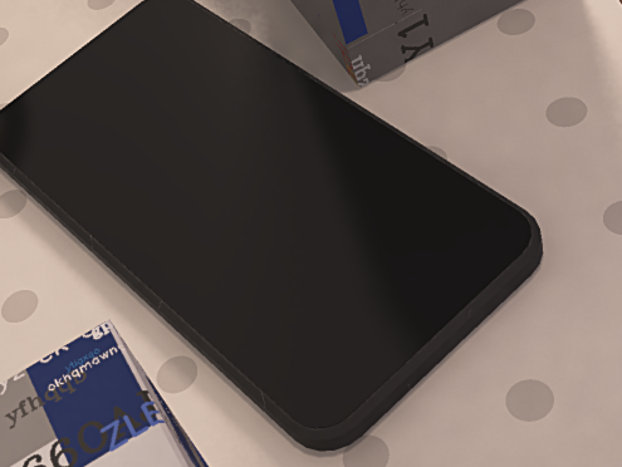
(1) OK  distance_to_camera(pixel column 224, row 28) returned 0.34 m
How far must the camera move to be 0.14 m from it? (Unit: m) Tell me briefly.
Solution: That comes to 0.2 m.
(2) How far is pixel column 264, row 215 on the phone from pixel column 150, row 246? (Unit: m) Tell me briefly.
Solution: I get 0.03 m.
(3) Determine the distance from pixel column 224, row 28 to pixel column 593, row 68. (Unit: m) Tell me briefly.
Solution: 0.1 m
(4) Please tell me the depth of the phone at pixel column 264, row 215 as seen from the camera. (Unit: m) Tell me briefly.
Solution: The depth is 0.29 m.
